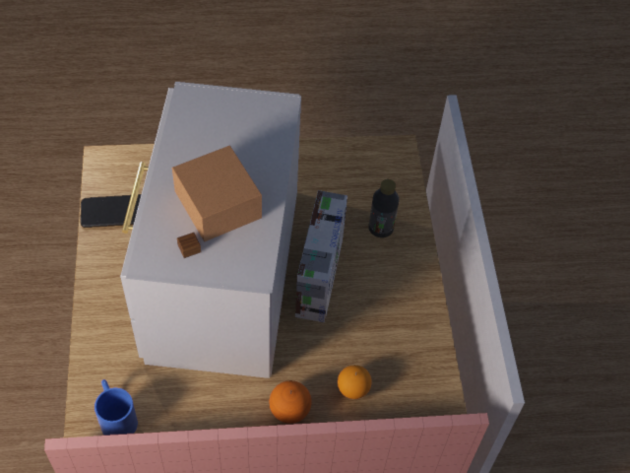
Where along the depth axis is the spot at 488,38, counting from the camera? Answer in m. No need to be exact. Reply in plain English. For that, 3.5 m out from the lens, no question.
The distance from the camera to the spot at 488,38 is 3.5 m.
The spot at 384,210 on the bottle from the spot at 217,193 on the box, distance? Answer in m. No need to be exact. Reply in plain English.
As the crow flies, the spot at 384,210 on the bottle to the spot at 217,193 on the box is 0.5 m.
